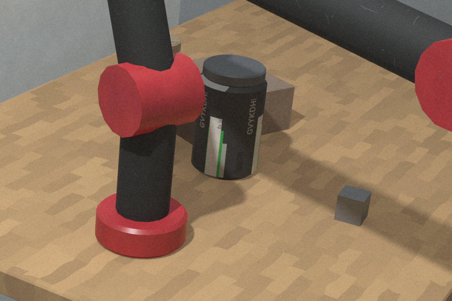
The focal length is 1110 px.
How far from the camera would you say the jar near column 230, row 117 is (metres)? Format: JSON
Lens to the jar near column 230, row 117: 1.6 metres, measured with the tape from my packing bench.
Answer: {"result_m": 1.6}
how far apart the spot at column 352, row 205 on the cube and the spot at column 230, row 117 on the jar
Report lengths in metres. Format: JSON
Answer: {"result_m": 0.22}
